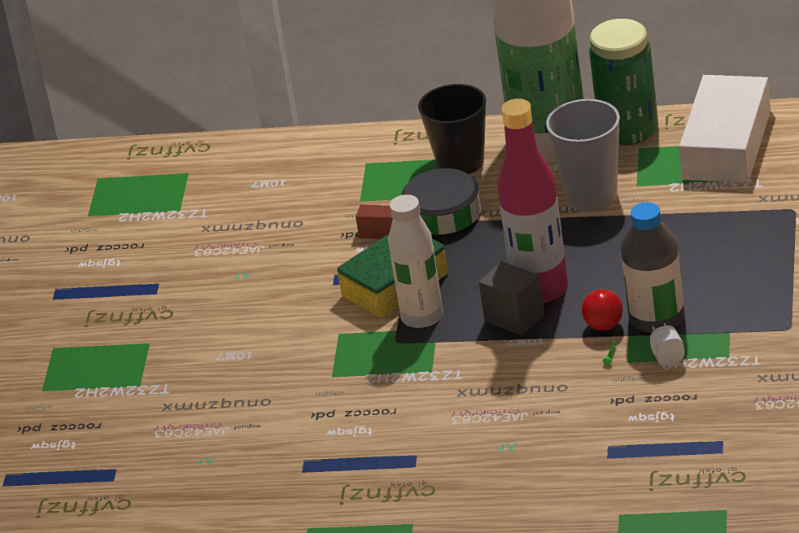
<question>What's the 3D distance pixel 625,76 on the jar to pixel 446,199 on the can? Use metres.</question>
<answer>Around 0.24 metres</answer>
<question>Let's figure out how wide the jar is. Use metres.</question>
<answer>Around 0.07 metres</answer>
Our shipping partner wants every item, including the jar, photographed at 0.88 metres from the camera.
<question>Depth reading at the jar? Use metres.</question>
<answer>Around 3.86 metres</answer>
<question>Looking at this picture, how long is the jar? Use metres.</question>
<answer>Around 0.14 metres</answer>
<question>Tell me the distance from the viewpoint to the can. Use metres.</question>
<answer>Around 3.82 metres</answer>
